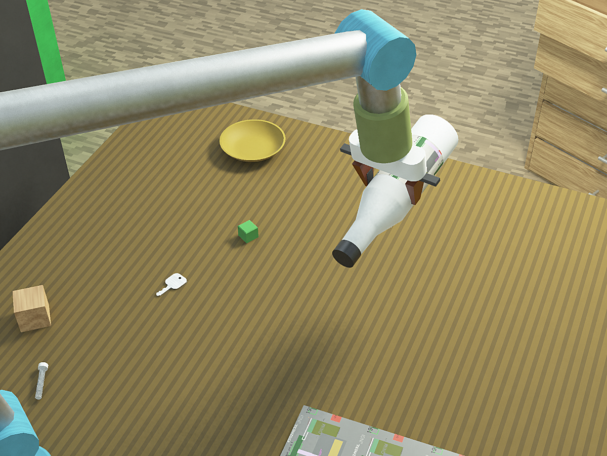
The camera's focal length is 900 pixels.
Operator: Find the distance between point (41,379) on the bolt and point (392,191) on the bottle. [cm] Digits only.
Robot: 50.9
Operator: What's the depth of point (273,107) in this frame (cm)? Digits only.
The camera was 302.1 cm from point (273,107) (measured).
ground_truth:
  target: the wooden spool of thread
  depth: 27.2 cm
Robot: 302.1
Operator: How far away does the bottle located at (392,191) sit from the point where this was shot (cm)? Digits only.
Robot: 108.7
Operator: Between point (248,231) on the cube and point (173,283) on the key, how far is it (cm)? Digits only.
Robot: 13.7
